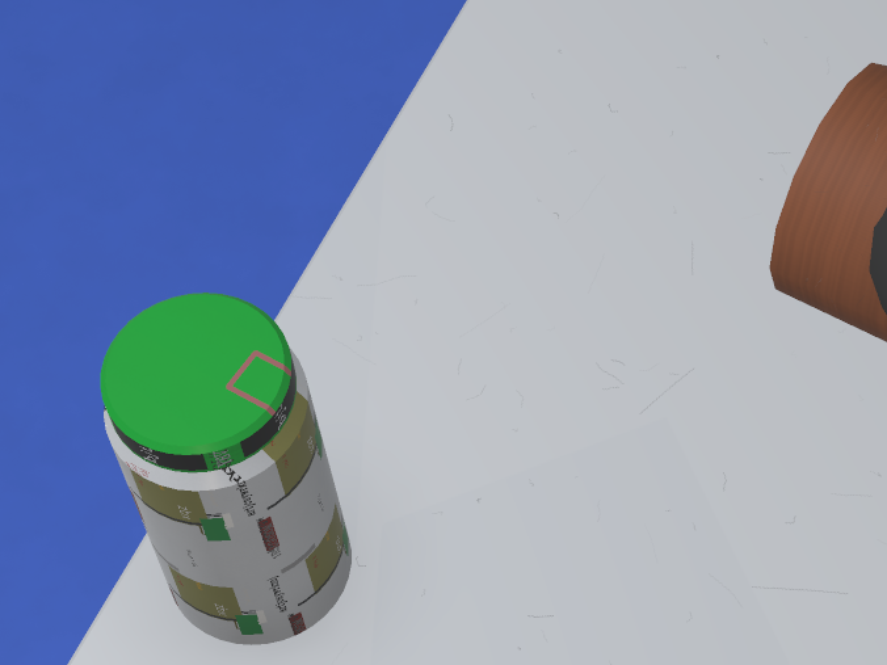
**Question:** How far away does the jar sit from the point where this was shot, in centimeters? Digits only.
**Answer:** 85.5

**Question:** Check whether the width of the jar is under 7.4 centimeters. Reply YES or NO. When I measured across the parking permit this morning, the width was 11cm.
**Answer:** YES

